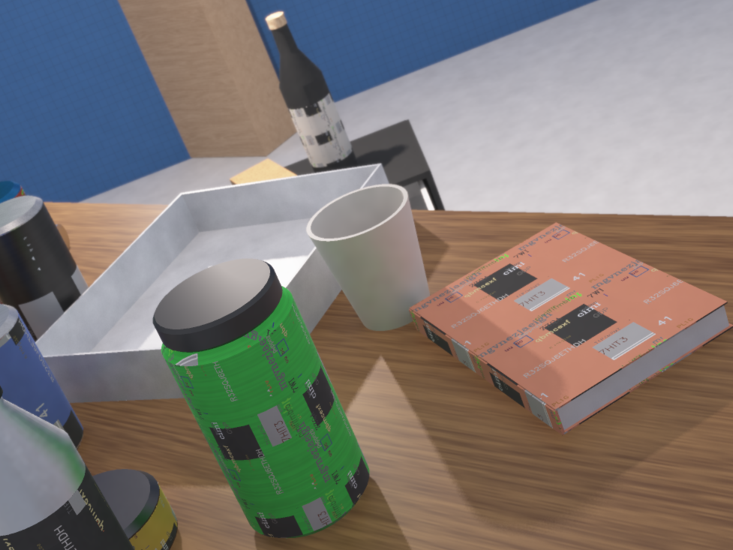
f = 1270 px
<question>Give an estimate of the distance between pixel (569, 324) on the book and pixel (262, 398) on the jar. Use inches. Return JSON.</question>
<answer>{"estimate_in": 8.3}</answer>
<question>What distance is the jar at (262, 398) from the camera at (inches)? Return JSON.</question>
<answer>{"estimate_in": 26.3}</answer>
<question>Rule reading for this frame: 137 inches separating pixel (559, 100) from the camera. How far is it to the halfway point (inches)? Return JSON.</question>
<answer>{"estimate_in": 68.5}</answer>
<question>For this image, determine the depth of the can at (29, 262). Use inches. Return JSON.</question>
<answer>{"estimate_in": 41.2}</answer>
